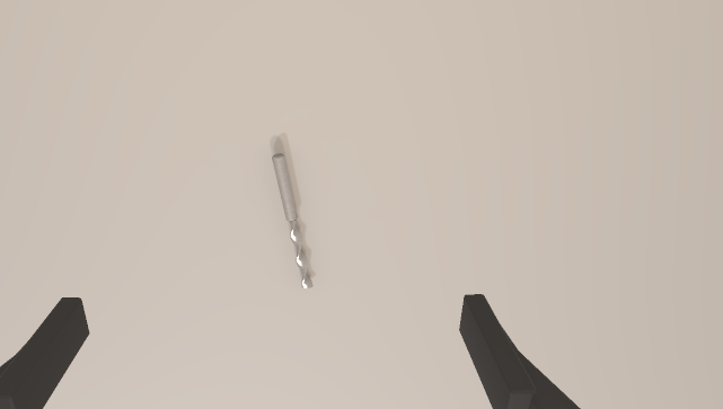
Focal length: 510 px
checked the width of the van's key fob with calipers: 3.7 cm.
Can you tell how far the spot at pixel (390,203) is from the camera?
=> 18.7 cm
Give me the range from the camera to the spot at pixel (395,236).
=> 19.4 cm
